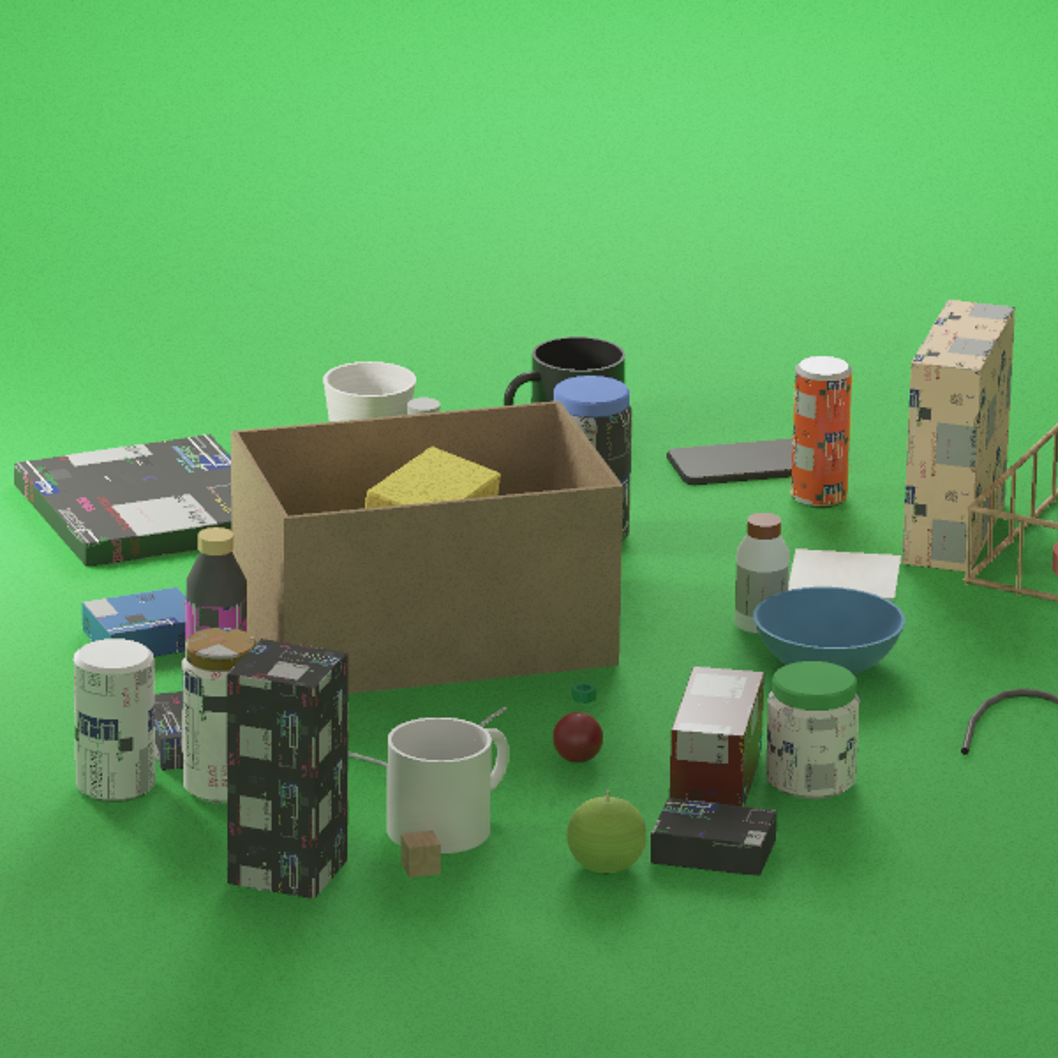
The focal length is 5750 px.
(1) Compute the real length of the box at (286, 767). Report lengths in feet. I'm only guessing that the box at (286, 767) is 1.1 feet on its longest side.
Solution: Somewhere around 0.7 feet.
